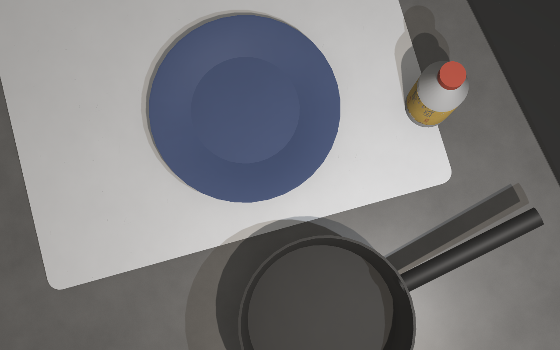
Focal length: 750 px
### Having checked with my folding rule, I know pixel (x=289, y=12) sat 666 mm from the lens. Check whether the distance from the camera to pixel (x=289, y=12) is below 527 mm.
no

